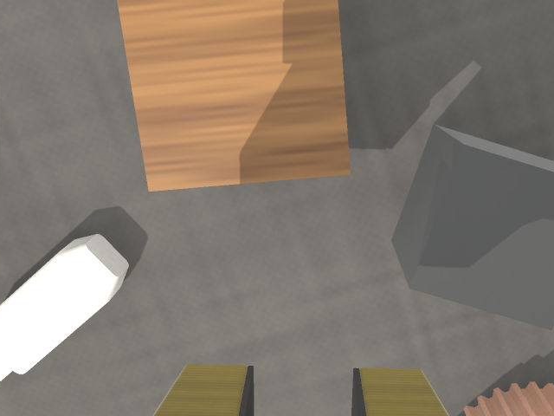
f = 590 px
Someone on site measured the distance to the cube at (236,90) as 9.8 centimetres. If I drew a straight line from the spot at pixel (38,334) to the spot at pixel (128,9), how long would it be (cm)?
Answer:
8
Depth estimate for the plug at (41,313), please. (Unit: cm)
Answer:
13.5
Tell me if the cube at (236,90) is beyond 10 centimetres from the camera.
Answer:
nope
